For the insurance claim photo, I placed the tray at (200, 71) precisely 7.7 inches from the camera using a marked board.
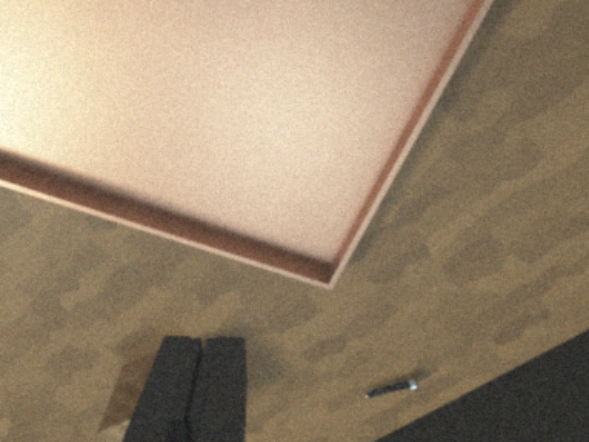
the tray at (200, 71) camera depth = 7.7 inches
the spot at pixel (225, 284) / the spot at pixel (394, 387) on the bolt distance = 3.9 inches
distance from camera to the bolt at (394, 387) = 11.1 inches
